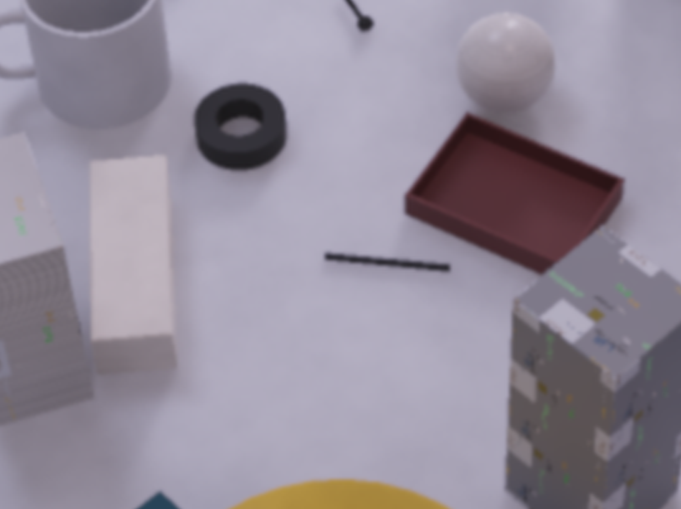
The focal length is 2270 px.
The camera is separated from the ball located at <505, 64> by 1466 mm.
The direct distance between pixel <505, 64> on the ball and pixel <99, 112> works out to 271 mm.
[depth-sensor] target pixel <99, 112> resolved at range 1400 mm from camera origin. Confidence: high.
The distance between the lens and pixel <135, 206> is 1328 mm.
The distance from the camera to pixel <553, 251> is 1337 mm.
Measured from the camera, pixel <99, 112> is 1400 mm away.
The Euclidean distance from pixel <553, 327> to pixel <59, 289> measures 275 mm.
